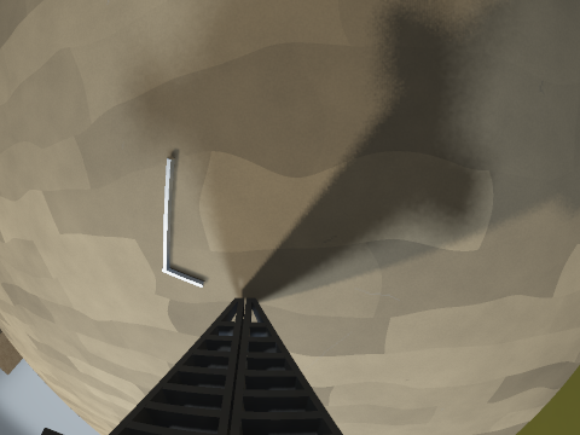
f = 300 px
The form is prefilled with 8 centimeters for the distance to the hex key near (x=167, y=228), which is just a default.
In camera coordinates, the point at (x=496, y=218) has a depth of 9.3 centimeters.
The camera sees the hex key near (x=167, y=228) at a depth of 11.8 centimeters.
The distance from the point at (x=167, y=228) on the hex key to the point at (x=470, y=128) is 12.2 centimeters.
